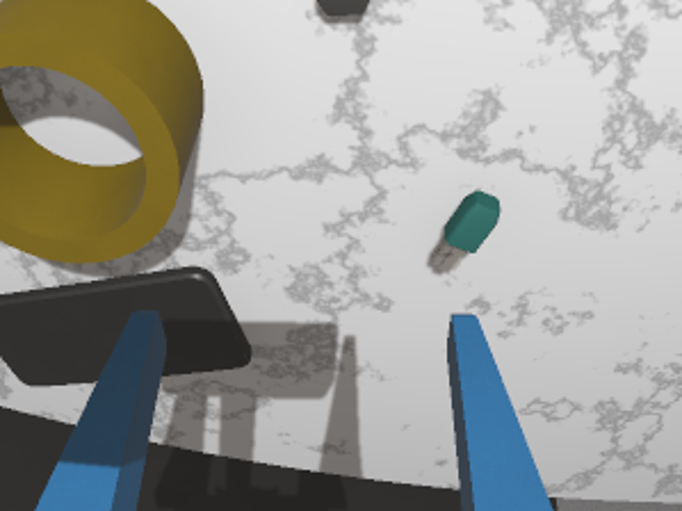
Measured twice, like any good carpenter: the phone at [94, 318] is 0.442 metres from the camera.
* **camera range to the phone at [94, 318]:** 0.442 metres
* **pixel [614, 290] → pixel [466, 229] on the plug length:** 0.118 metres
